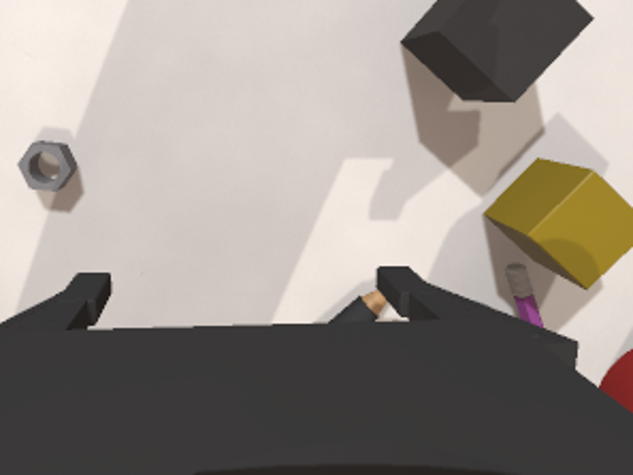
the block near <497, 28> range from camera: 137 mm
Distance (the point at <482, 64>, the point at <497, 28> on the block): 11 mm
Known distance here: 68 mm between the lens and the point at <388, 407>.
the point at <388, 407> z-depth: 68 mm
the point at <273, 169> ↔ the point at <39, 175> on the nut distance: 79 mm
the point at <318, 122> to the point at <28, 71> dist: 98 mm
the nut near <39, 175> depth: 142 mm
